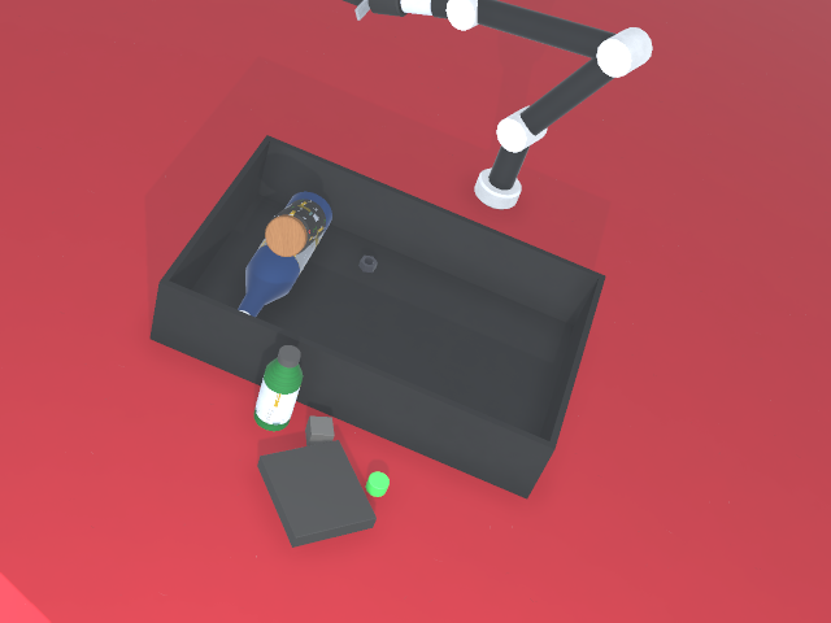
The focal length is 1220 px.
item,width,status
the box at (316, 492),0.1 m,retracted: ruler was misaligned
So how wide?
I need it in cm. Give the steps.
Depth ~ 165.4 cm
Opposite edges: (275, 509), (354, 475)
Size in pixels = sqrt((354 - 275)**2 + (509 - 475)**2) = 86 px
Actual size = depth * size in pixels / focal length = 165.4 * 86 / 1220 = 11.7 cm
